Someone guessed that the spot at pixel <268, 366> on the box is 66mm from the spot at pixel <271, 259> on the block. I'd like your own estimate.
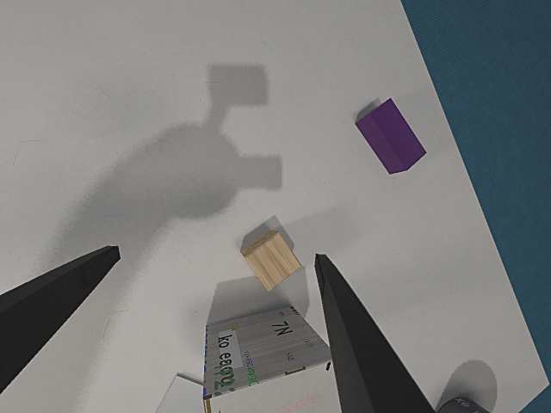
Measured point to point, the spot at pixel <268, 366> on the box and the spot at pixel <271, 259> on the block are 76mm apart.
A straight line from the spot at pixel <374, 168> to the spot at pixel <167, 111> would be 213mm long.
